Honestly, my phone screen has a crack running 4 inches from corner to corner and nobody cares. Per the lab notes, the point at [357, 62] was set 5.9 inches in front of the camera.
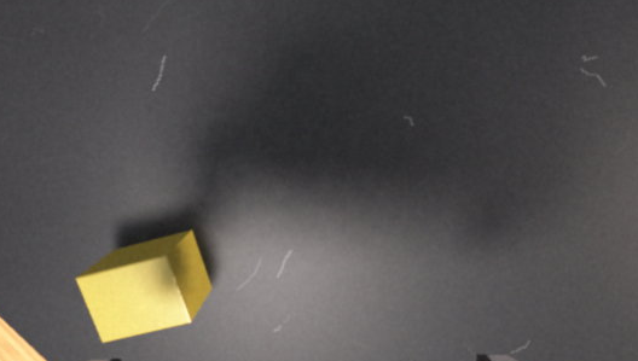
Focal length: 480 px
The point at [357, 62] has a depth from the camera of 5.9 inches.
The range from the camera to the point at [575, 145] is 6 inches.
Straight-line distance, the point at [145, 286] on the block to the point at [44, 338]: 2.7 inches.
